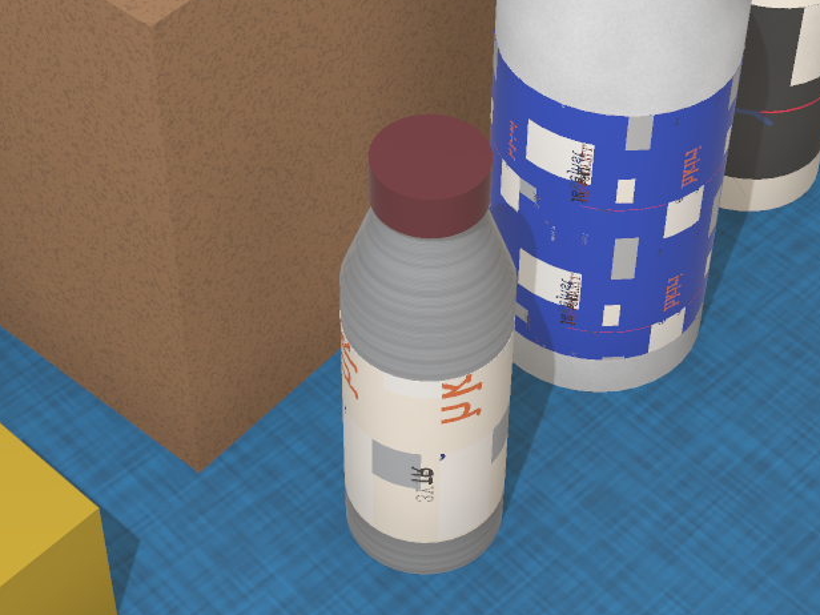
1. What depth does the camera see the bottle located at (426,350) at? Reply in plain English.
The camera sees the bottle located at (426,350) at a depth of 46.3 centimetres.
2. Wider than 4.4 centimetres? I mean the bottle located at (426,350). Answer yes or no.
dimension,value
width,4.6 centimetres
yes
